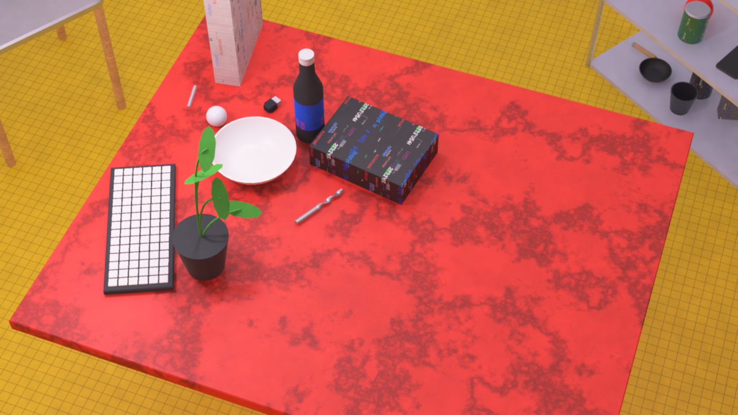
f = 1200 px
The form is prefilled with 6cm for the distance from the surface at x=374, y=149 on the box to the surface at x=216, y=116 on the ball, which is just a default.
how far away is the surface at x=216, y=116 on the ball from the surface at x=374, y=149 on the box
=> Close to 34cm.
